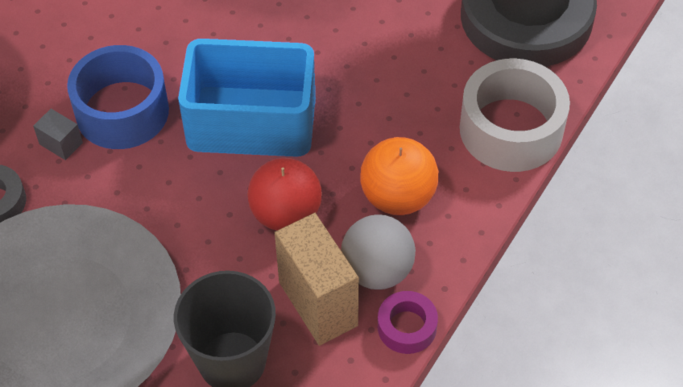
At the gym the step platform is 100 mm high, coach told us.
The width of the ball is 59 mm.
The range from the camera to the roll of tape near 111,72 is 1283 mm.
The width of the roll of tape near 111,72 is 89 mm.
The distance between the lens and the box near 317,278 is 1067 mm.
